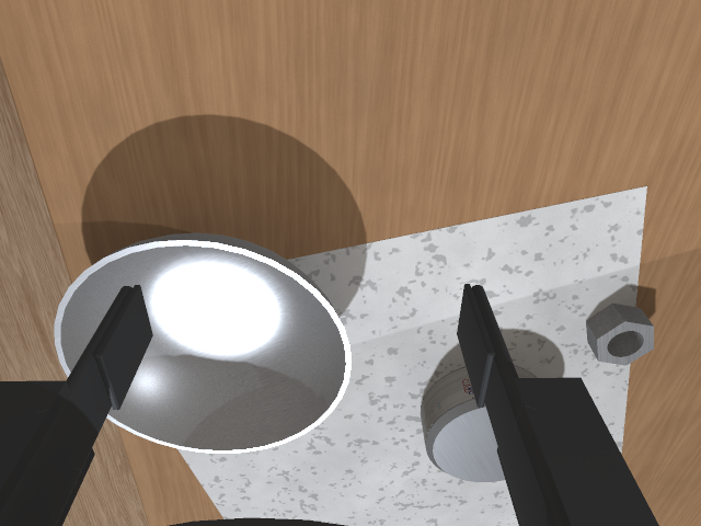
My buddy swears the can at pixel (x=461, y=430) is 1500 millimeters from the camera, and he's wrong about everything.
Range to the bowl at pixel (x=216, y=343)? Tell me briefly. Depth: 322 millimeters.
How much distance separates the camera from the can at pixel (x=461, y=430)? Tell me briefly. Its depth is about 324 millimeters.
